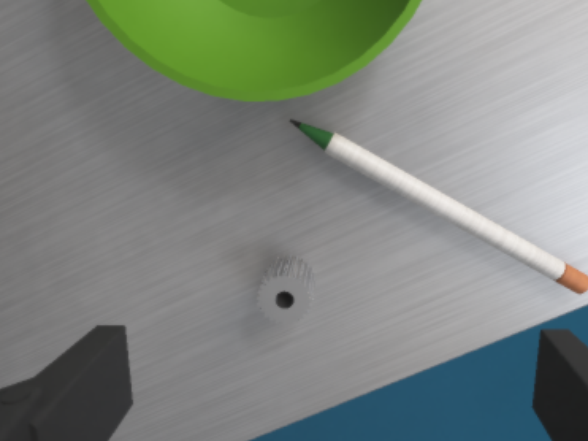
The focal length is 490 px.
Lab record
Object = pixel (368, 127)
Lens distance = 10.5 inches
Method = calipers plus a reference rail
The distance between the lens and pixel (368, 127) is 10.5 inches.
